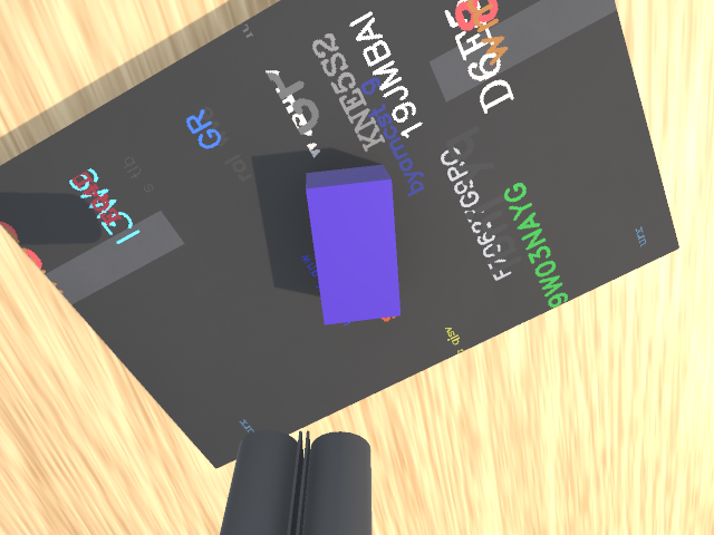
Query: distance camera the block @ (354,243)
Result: Depth: 17.9 cm.
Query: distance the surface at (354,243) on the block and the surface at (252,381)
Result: It comes to 8.7 cm.
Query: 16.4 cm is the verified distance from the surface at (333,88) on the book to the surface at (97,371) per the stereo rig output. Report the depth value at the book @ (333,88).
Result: The depth is 18 cm.
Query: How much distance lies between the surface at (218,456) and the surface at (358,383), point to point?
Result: 7.6 cm
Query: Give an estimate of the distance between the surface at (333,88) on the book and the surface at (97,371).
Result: Straight line: 16.4 cm.
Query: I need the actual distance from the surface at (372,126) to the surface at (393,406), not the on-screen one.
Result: Straight line: 13.9 cm.
